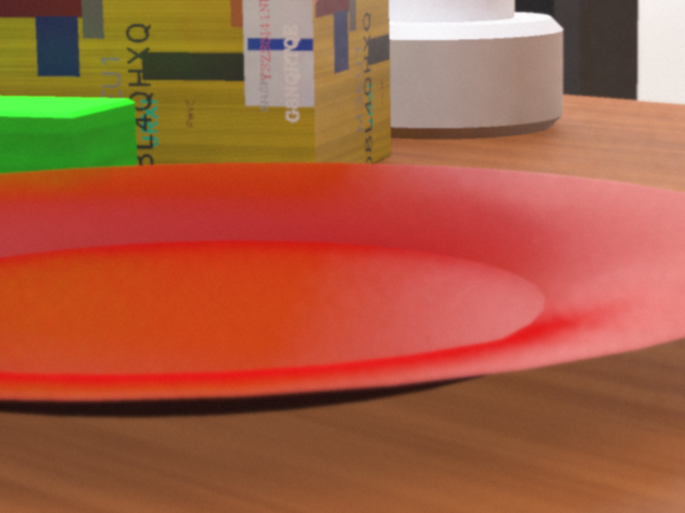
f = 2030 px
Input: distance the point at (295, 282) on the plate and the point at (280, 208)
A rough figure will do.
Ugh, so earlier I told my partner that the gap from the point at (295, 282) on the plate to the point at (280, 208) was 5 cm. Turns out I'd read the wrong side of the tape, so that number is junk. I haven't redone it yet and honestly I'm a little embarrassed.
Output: 6 cm
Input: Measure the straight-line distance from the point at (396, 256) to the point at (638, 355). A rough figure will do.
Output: 8 cm
